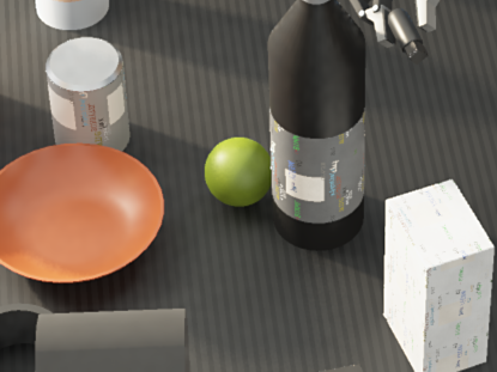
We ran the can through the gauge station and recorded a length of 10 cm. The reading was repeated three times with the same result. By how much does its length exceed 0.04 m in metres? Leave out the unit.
0.06
